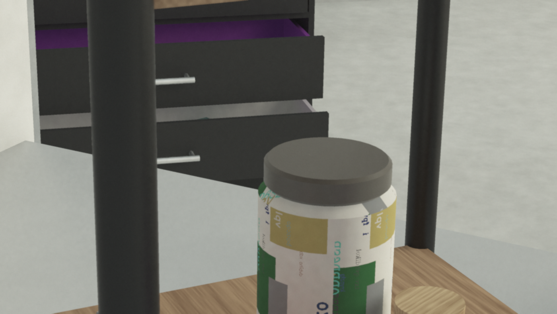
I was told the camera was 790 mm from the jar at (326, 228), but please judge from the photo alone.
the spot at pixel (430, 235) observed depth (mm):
881
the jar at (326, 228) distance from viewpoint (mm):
666
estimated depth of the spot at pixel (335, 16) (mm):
4096
